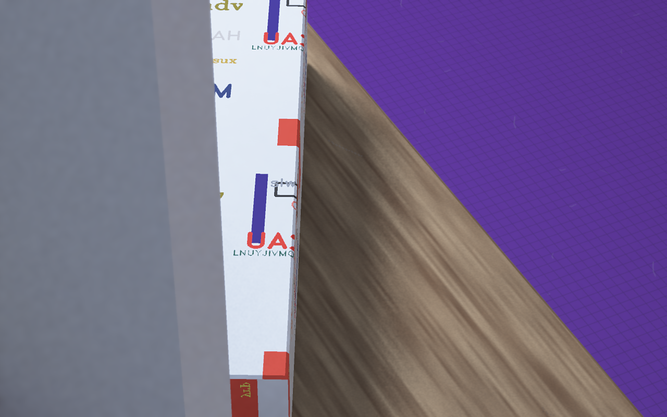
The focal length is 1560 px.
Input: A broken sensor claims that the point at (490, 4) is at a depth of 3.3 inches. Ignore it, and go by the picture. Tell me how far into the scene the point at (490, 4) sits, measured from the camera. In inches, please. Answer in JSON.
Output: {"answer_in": 86.1}
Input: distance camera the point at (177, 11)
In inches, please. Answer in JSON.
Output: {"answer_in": 8.7}
